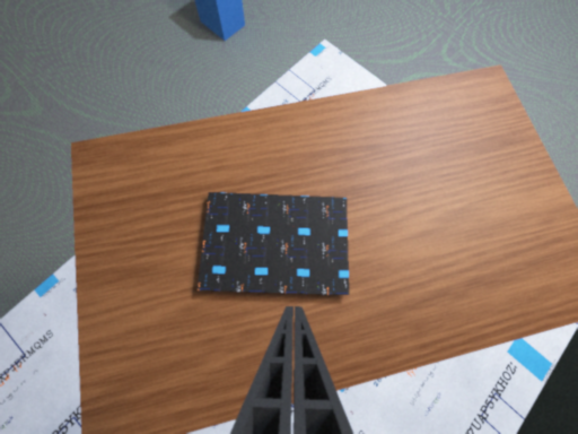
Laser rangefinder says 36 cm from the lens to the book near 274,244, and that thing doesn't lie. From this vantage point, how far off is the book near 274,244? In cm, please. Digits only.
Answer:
36
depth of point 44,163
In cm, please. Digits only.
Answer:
121
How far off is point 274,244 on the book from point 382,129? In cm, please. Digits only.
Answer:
24
